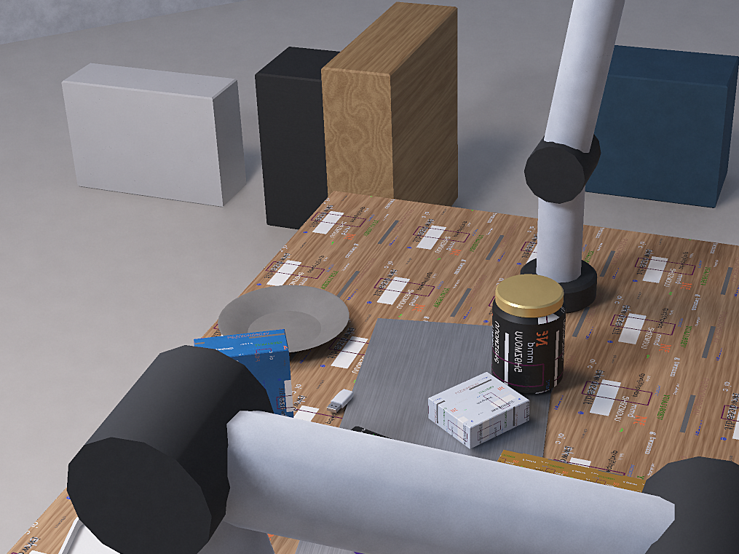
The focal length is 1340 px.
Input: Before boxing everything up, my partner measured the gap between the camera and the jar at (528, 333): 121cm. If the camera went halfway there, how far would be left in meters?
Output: 0.605
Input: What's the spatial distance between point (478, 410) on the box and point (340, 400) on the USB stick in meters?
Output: 0.134
